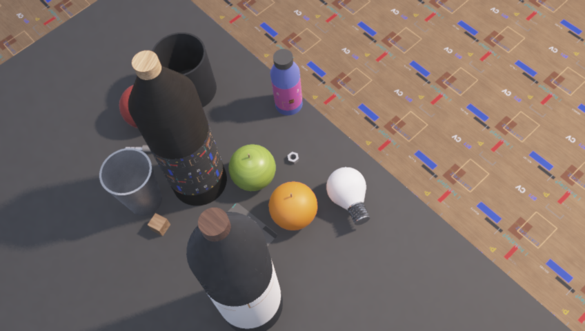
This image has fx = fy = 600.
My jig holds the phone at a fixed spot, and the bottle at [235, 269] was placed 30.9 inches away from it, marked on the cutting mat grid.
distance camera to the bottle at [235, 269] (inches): 30.9
